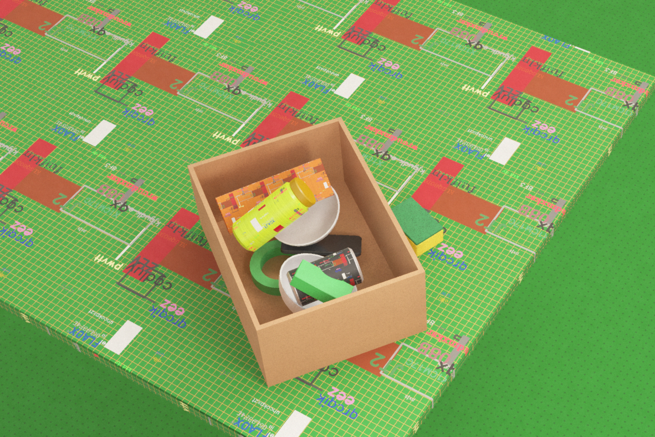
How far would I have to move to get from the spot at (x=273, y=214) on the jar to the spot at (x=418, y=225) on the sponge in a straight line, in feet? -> 1 foot
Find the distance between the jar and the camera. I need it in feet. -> 7.5 feet
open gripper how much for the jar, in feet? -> 0.2 feet
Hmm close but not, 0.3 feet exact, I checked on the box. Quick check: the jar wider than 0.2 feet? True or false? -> True
